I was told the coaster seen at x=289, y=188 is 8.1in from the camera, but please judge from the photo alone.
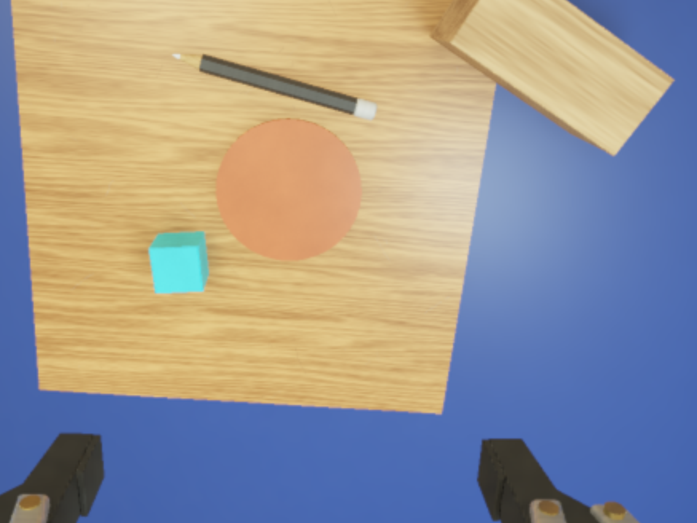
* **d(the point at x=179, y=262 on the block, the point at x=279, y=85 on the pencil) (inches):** 4.9
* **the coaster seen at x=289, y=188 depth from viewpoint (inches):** 17
